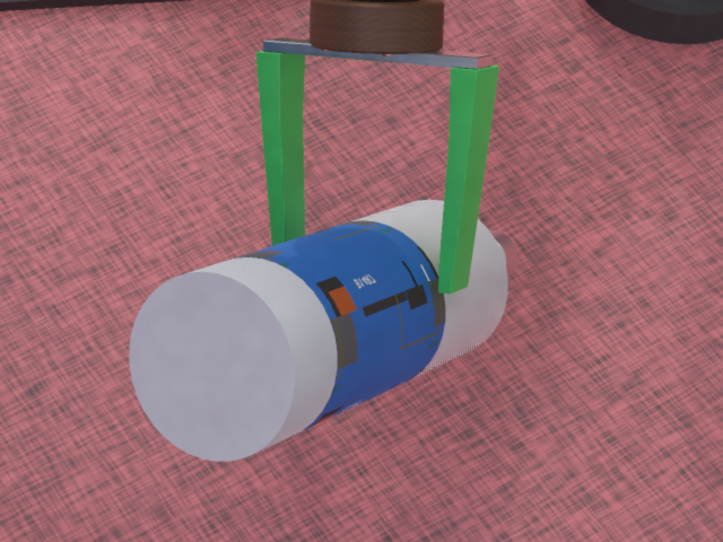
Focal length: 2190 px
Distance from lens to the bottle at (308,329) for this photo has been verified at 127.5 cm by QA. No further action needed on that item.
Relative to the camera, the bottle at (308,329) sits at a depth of 127.5 cm.
